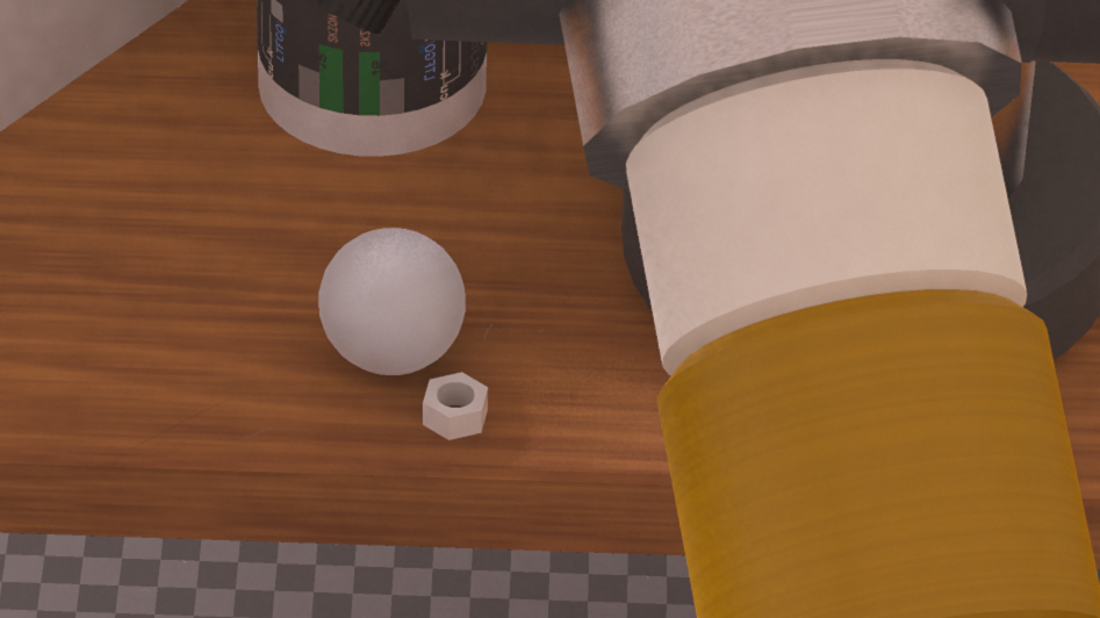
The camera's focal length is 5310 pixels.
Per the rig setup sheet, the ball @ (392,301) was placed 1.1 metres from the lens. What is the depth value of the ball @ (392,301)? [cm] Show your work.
Depth = 110.0 cm (from the question)
There's nothing to calculate: the depth is 110.0 cm.
